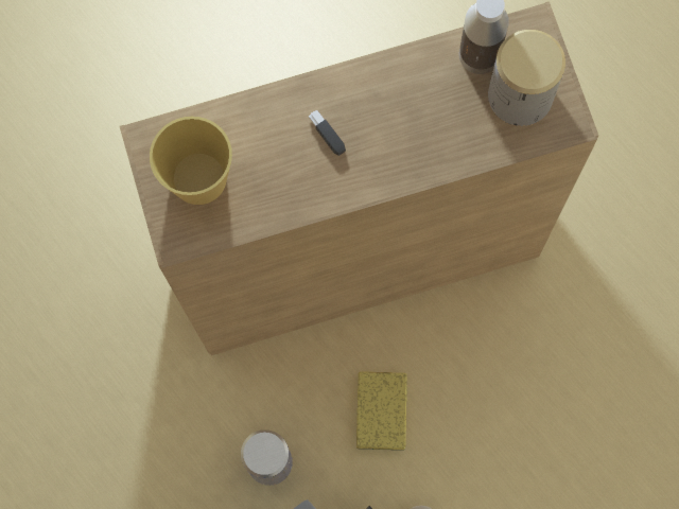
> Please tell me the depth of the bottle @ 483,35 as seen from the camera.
about 5 ft
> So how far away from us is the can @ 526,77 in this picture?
about 4.9 ft
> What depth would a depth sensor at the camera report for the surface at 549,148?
about 5.3 ft
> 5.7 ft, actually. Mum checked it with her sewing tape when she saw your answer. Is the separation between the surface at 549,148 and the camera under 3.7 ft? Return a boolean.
false
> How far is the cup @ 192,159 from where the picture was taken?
about 5.7 ft
